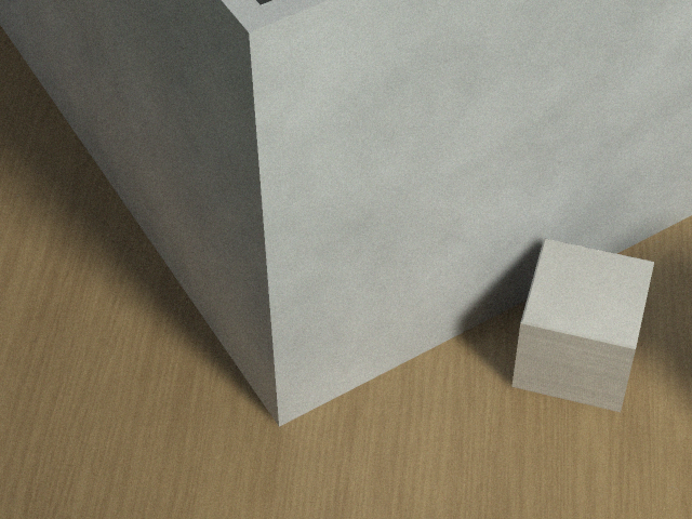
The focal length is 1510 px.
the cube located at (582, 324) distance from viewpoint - 0.608 m
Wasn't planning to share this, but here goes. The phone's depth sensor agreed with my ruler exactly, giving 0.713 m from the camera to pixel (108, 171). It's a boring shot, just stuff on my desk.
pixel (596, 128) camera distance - 0.608 m
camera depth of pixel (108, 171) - 0.713 m
